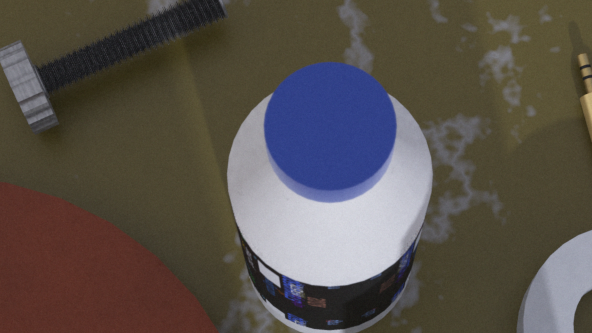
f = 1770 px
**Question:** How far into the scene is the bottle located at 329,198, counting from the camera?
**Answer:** Close to 15.9 in.

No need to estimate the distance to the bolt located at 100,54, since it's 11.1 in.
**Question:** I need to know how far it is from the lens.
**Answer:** 11.1 in from the camera.

